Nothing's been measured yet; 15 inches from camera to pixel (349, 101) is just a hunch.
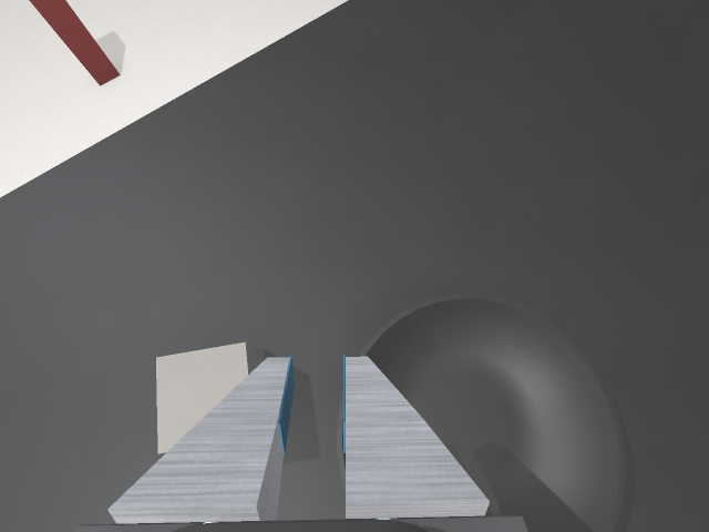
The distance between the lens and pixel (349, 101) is 12 inches.
